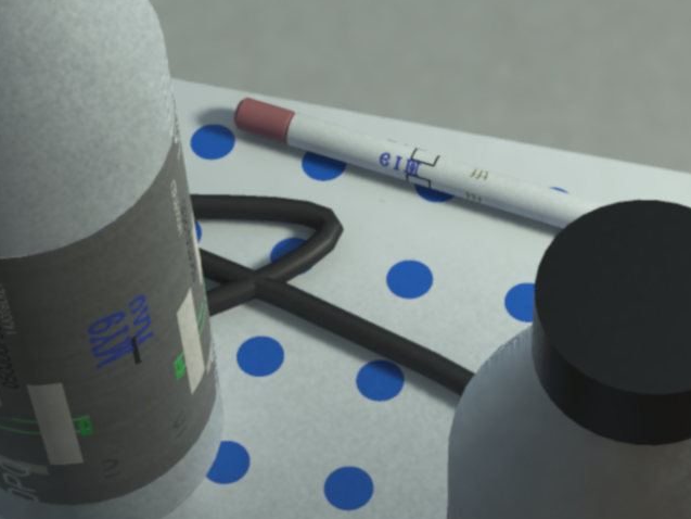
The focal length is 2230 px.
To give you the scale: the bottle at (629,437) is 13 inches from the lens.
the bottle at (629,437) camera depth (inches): 13
